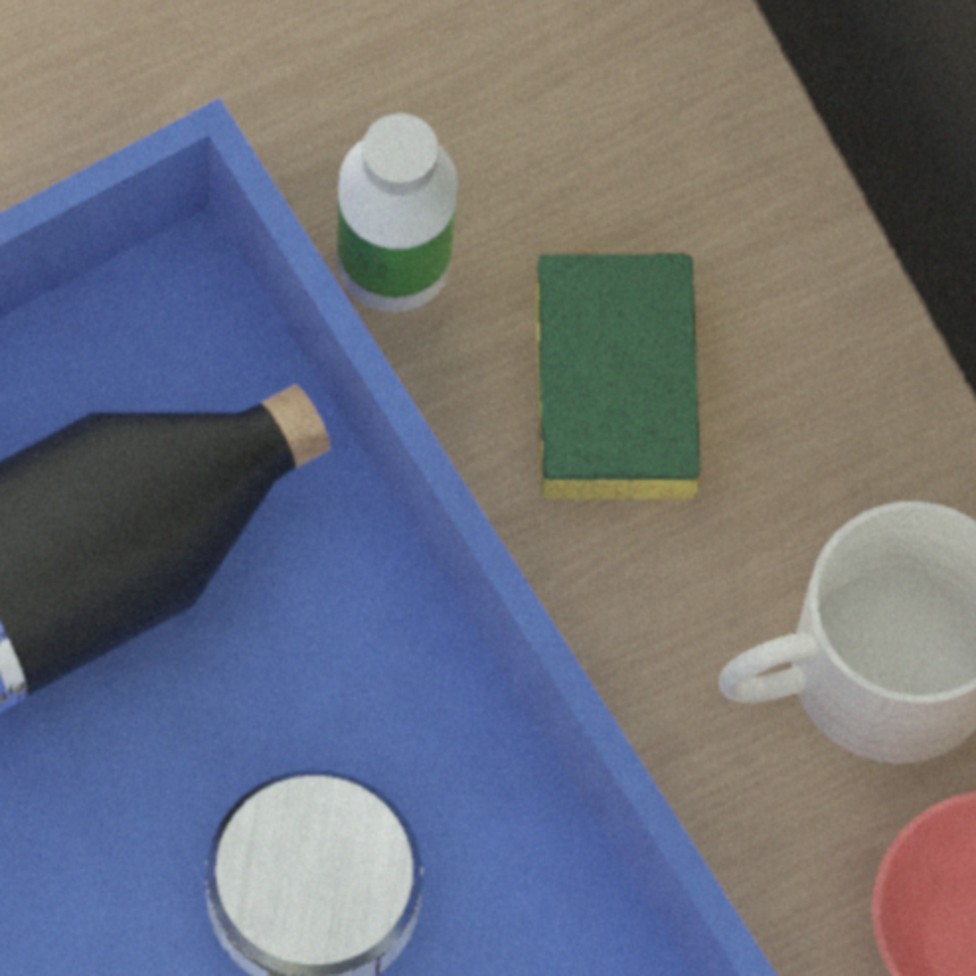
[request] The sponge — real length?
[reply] 0.1 metres
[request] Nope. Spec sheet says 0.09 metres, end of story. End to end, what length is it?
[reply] 0.09 metres
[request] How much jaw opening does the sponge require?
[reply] 0.06 metres
